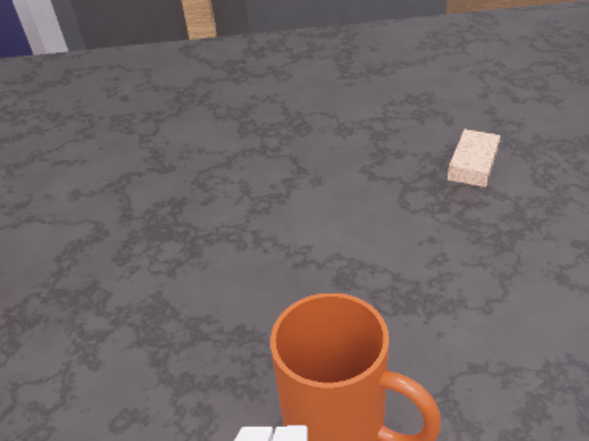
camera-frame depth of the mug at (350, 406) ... 0.31 m
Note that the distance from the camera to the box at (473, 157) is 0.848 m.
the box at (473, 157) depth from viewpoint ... 0.848 m
